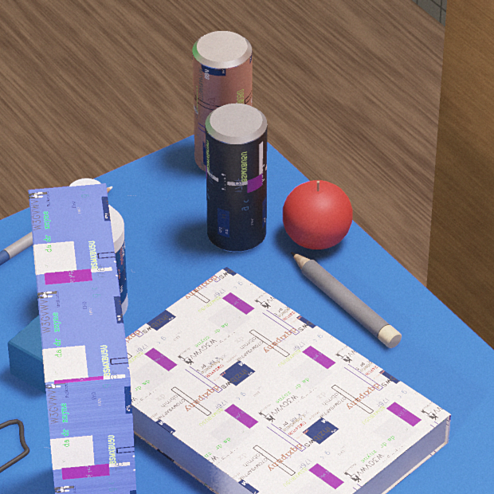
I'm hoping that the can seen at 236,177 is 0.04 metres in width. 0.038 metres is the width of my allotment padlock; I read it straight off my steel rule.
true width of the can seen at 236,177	0.05 metres
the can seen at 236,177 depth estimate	1.96 metres
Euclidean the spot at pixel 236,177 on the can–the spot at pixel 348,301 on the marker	0.14 metres
